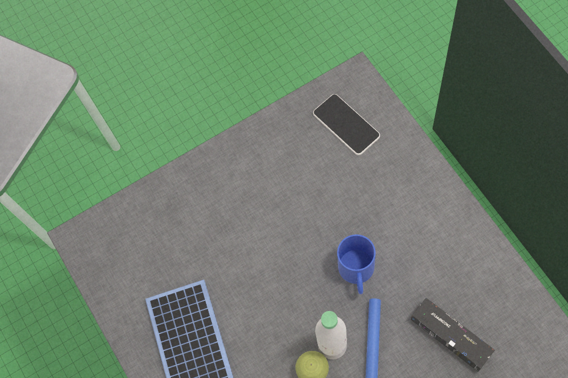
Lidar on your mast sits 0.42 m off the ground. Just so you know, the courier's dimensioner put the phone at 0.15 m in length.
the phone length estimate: 0.15 m
